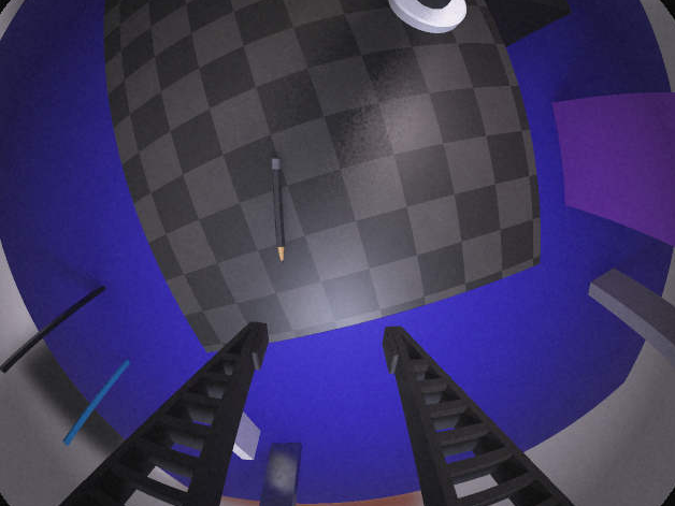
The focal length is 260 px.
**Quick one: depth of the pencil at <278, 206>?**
26.1 centimetres

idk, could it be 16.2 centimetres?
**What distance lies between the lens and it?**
26.1 centimetres

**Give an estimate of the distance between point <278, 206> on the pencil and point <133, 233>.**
157 centimetres

